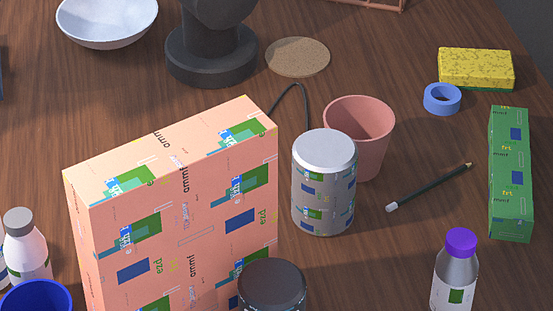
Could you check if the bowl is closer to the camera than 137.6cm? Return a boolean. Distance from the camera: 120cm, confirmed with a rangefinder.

true

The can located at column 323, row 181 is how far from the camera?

85.6cm

